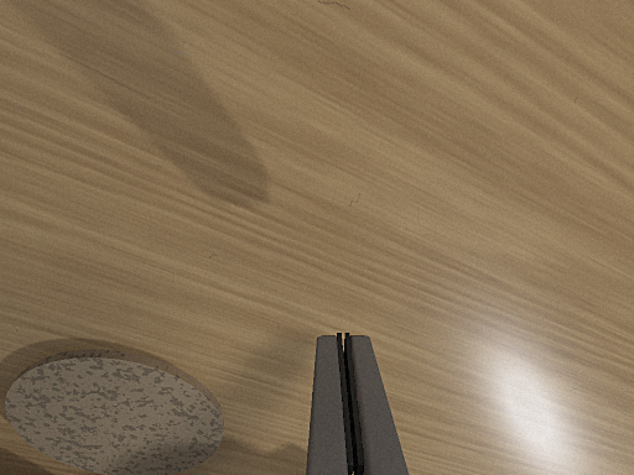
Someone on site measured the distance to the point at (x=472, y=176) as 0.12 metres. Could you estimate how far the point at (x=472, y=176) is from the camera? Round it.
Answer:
The stated value is 0.12 metres.
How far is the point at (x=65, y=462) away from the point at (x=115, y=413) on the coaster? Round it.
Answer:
0.05 metres
